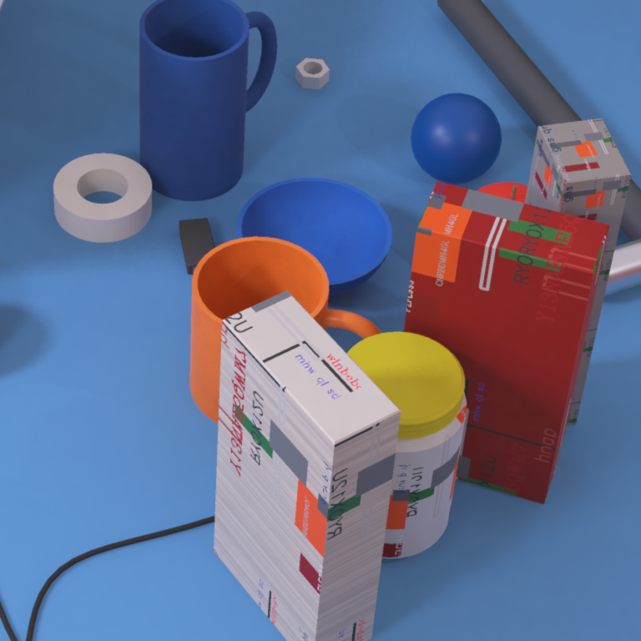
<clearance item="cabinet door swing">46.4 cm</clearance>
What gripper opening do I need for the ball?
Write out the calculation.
Depth ≈ 132.1 cm
Edges: (416, 158), (496, 118)
Size in pixels = √((496 − 416)² + (158 − 118)²) = 89 px
Focal length ≈ 2130 px
Actual size = depth × size in pixels ÷ focal length = 132.1 × 89 ÷ 2130 = 5.5 cm
